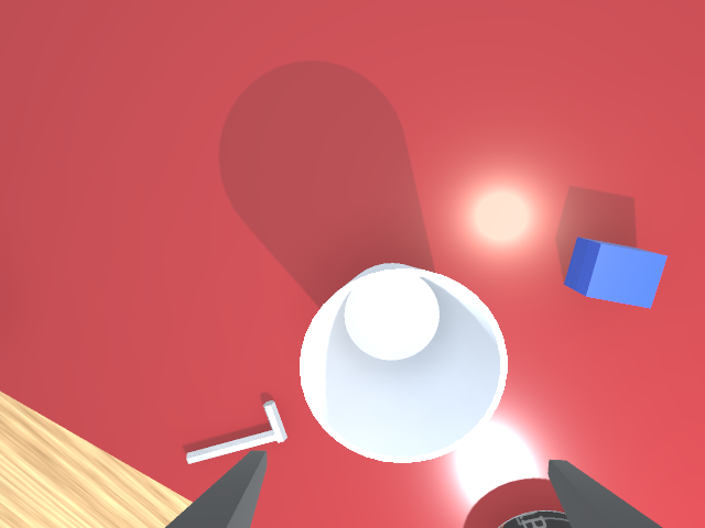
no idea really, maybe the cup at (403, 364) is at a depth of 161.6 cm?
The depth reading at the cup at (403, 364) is 28.2 cm.
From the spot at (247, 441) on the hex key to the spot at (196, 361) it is 6.1 cm.
